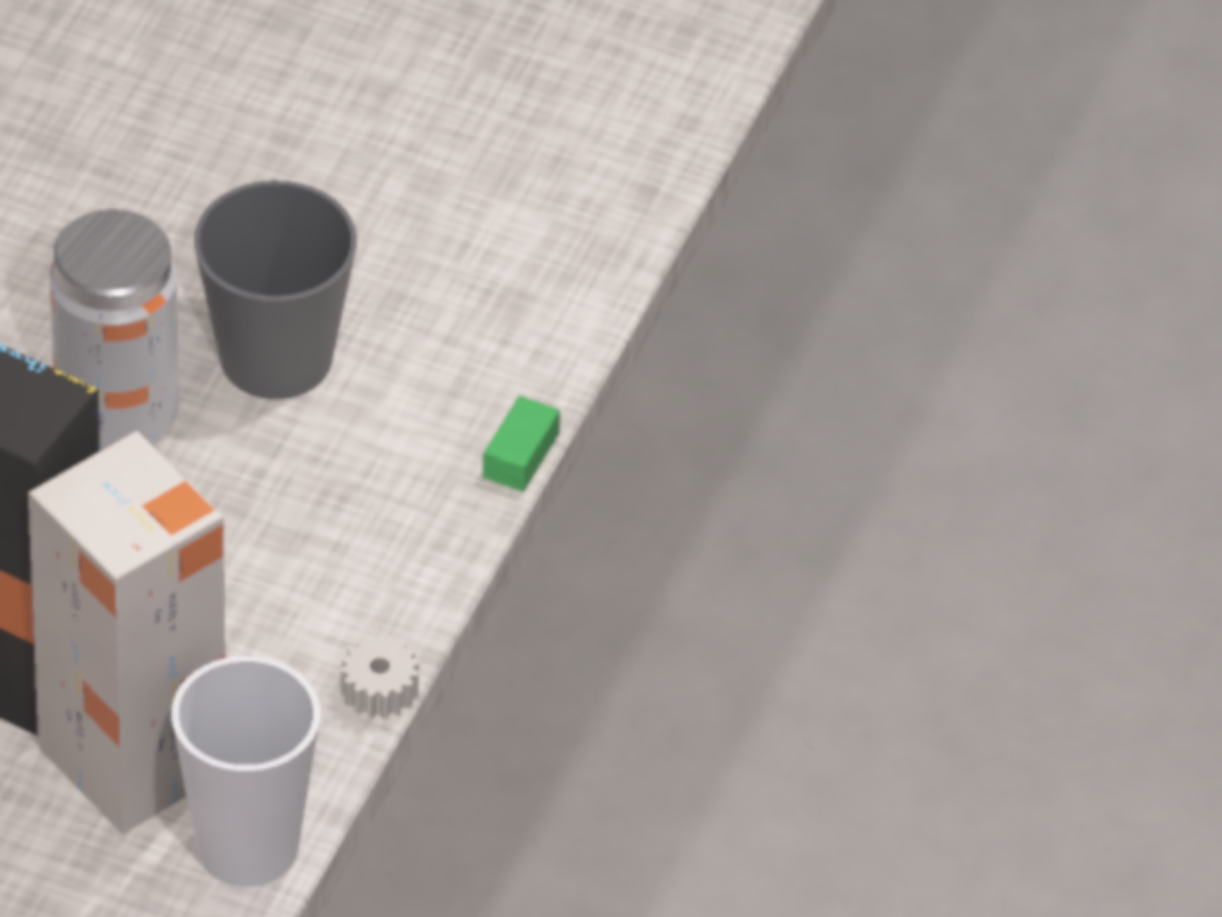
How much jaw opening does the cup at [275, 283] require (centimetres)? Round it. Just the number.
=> 7
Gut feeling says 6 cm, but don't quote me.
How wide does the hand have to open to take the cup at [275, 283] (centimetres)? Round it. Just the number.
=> 7
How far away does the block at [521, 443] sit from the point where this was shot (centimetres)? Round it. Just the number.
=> 451
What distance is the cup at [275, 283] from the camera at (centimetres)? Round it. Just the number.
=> 457
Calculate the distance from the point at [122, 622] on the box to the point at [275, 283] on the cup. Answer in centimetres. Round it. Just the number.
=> 37
